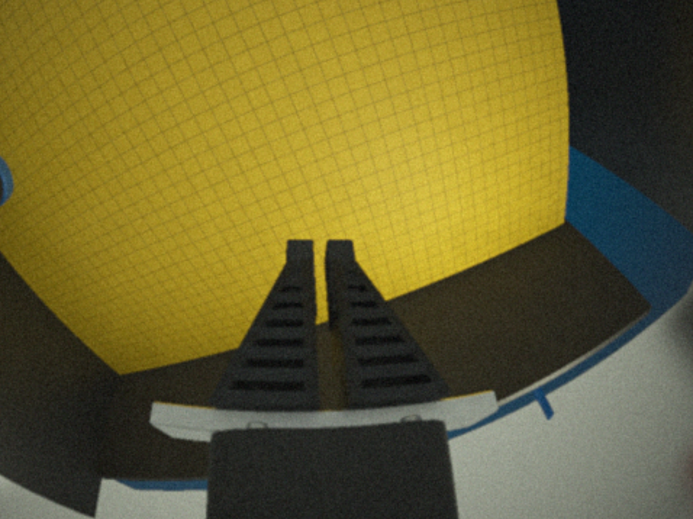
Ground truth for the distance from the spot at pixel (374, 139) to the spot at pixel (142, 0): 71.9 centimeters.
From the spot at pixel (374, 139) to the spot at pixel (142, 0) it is 71.9 centimeters.
